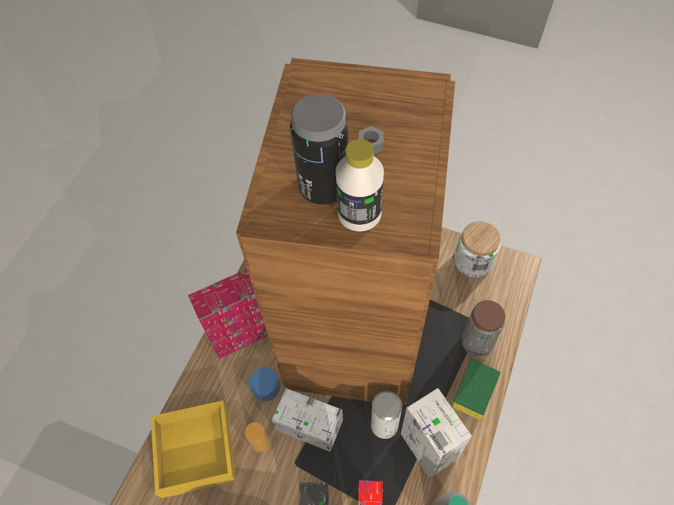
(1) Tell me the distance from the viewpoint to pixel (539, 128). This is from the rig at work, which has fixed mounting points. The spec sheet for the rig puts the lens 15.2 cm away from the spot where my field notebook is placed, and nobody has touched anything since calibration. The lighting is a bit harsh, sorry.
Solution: Roughly 263.1 cm.
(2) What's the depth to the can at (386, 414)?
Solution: Roughly 108.7 cm.
